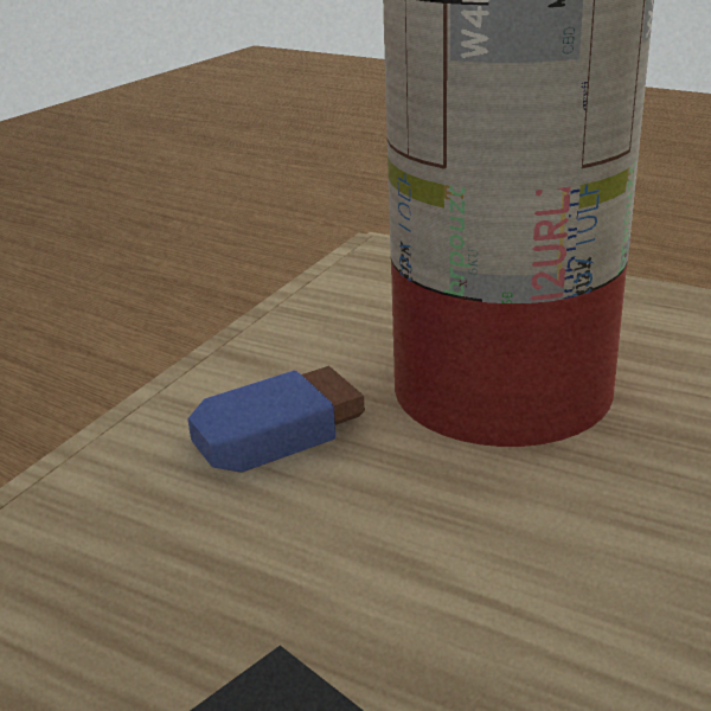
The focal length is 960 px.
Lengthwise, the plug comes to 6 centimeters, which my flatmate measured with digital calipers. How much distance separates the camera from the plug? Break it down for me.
True span = 6.0 cm (as stated)
Edge pixels: (195, 444), (358, 392)
Span in pixels = sqrt((358 - 195)^2 + (444 - 392)^2) = 171 px
Distance from the camera = focal length * true span / span in pixels = 960 * 6.0 / 171 = 33.7 cm
